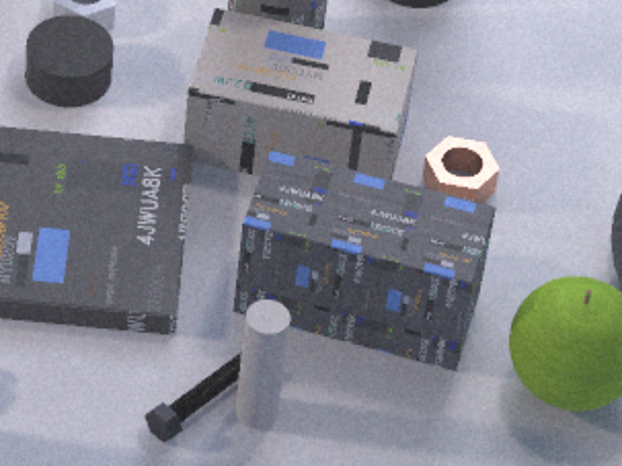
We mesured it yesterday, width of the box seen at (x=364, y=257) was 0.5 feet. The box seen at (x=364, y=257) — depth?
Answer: about 6.4 feet
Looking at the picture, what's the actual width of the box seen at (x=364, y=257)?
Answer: 0.5 feet
